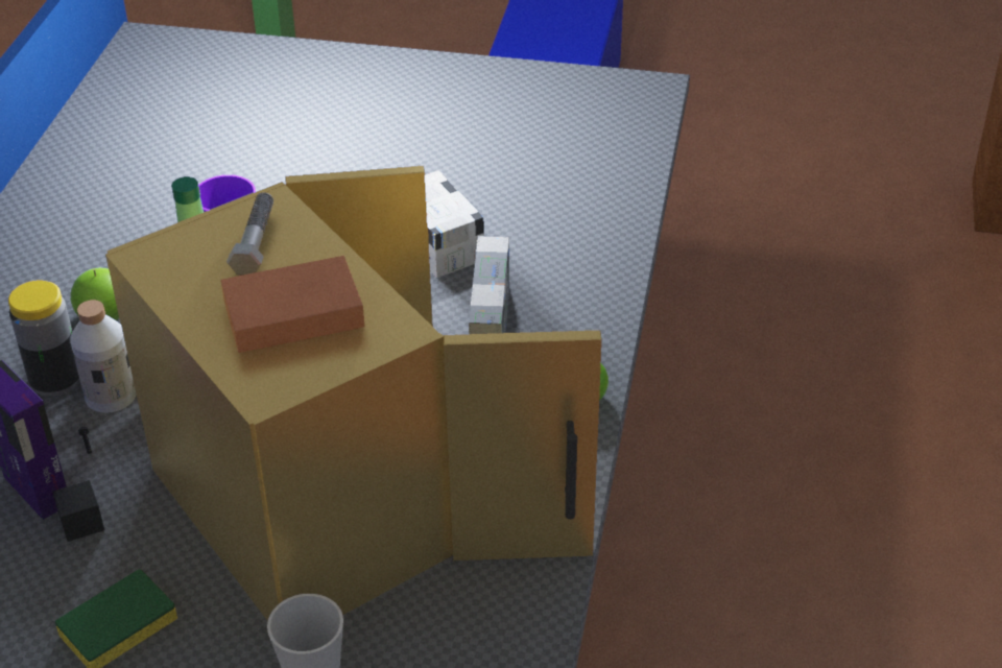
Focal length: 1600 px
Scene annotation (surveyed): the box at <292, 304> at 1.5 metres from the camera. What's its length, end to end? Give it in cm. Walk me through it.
Distance = 150.0 cm (from the question)
Edge pixels: (229, 316), (357, 290)
Size in pixels = √((357 − 229)² + (316 − 290)²) = 131 px
True size = distance × size in pixels / focal length = 150.0 × 131 / 1600 = 12.3 cm
